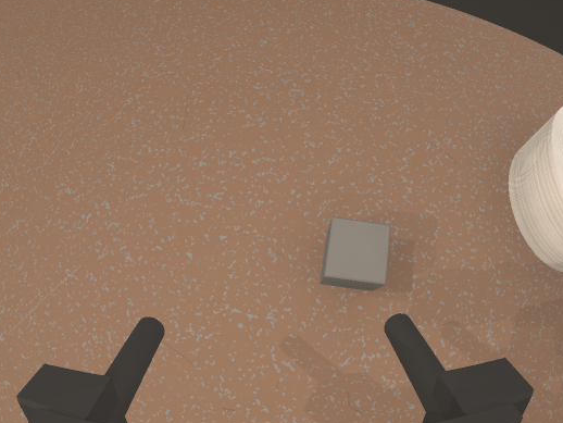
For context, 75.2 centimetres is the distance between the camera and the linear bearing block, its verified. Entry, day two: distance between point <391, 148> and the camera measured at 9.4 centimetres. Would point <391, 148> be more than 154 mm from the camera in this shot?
No
